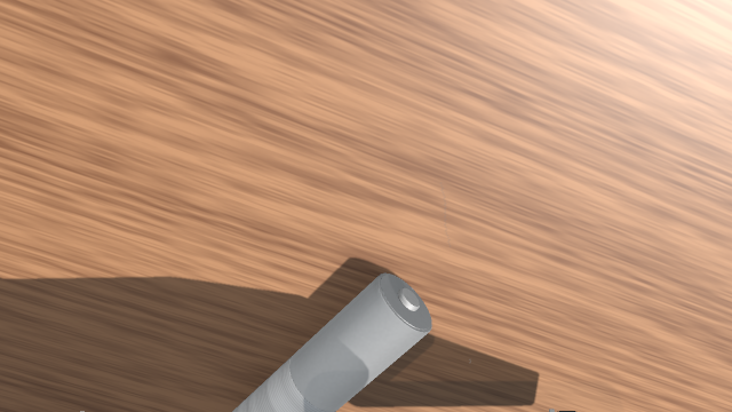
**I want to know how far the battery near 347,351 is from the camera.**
13.2 cm.

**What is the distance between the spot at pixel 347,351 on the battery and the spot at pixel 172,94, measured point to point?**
5.6 cm.

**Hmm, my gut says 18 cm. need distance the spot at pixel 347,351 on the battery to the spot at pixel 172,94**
5.6 cm.

